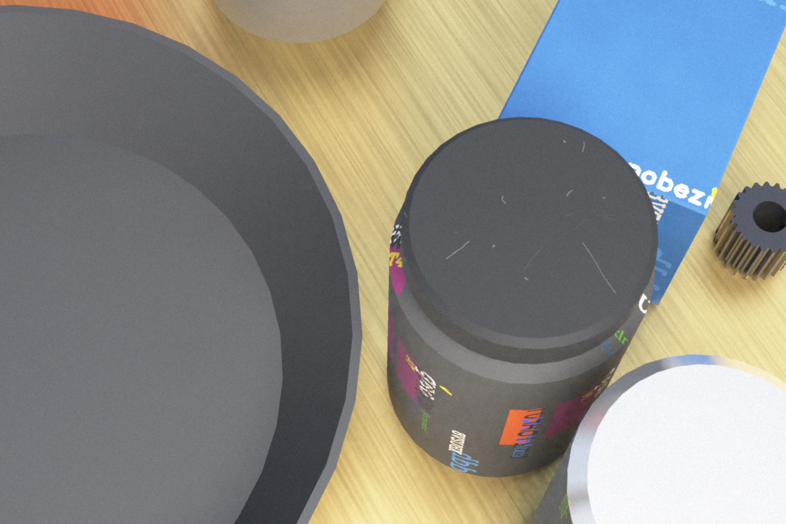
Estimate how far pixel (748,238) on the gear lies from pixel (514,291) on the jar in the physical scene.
0.144 m
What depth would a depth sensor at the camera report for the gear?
0.42 m
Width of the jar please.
0.067 m
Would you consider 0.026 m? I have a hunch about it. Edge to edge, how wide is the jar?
0.067 m
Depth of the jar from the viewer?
0.307 m
